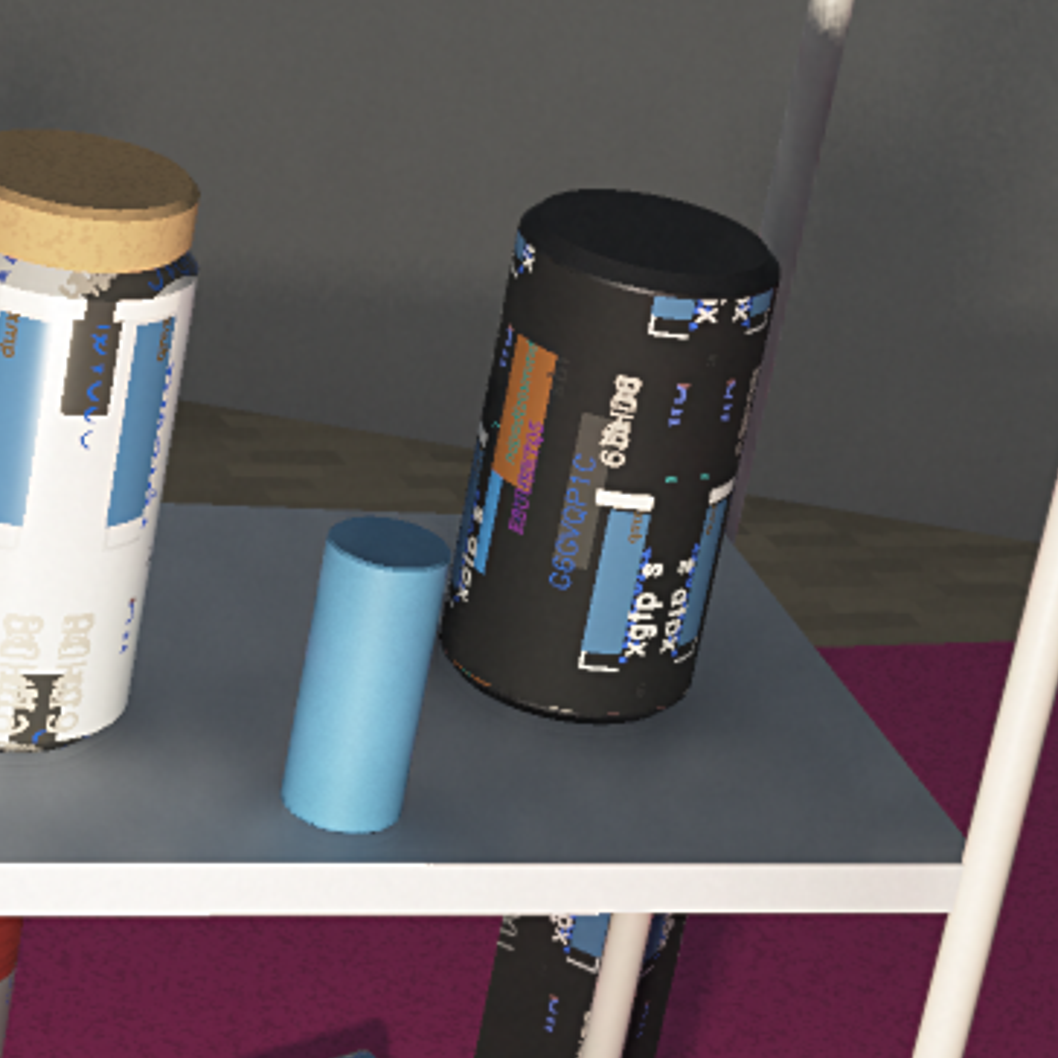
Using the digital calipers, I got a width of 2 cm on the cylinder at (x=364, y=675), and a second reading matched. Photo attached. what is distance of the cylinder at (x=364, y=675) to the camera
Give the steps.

Physical size: about 2.0 cm (as stated)
Edges: (303, 664), (423, 685)
Apparent size = sqrt((423 - 303)^2 + (685 - 664)^2) = 122 px
Focal length: about 3680 px
Distance = focal length * physical size / apparent size = 3680 * 2.0 / 122 = 60.3 cm
